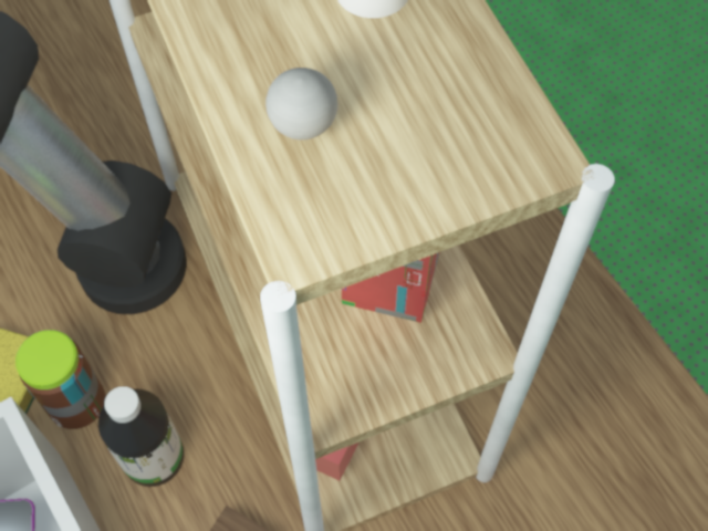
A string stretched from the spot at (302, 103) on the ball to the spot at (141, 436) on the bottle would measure 50.6 cm.
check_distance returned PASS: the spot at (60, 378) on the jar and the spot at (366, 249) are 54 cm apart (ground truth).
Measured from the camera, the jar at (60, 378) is 97.6 cm away.
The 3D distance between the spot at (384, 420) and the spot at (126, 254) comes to 38.8 cm.
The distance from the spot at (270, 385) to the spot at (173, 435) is 13 cm.
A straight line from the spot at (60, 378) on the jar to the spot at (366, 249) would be 54 cm long.
